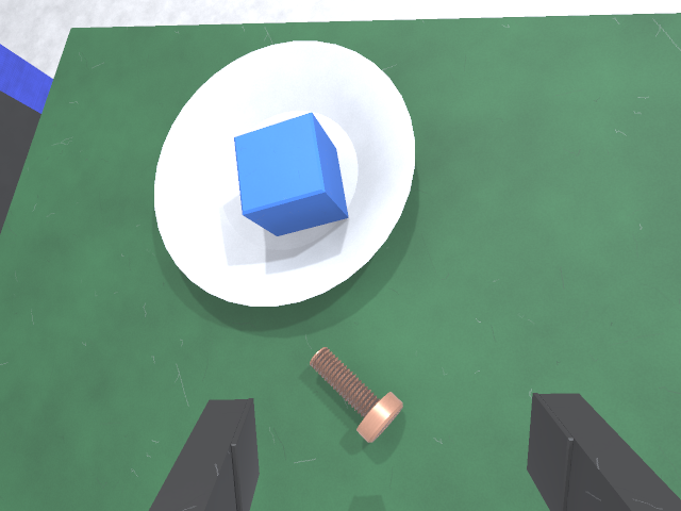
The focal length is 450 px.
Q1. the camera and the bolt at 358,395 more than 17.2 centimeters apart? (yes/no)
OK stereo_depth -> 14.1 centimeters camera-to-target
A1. no

